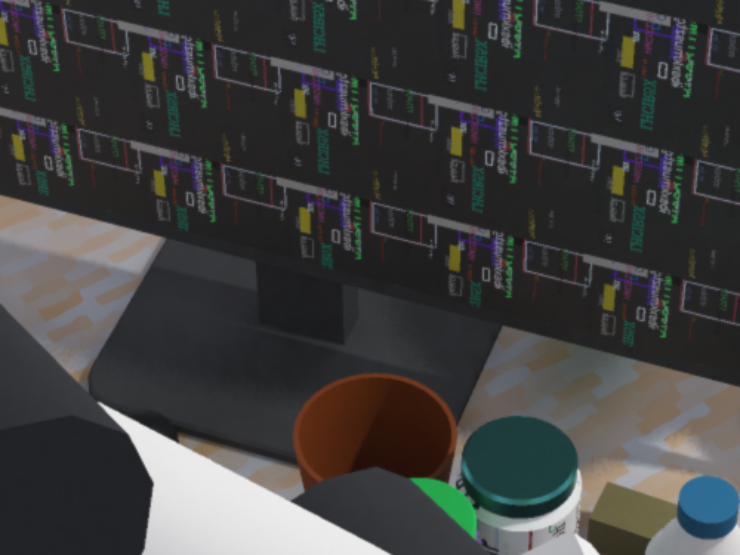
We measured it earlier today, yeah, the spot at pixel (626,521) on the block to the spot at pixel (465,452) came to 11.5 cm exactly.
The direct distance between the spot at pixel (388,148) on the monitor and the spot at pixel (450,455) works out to 13.4 cm.
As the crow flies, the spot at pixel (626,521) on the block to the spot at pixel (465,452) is 11.5 cm.
